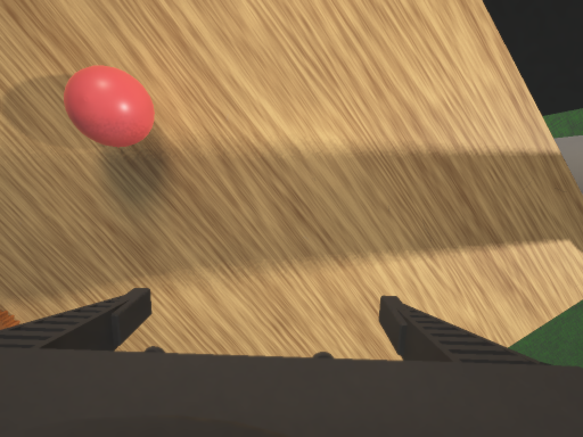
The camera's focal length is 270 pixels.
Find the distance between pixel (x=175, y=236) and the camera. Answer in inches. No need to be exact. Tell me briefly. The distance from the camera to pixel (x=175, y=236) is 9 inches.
The answer is 9 inches.

